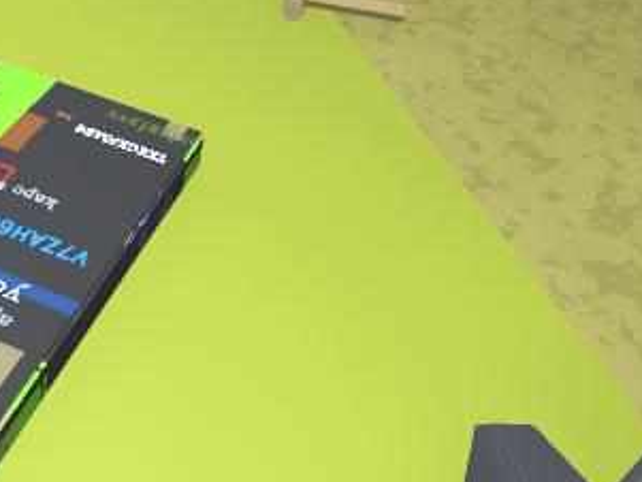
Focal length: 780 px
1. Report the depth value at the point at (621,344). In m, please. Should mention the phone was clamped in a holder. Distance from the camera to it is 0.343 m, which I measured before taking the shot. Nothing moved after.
0.343 m.
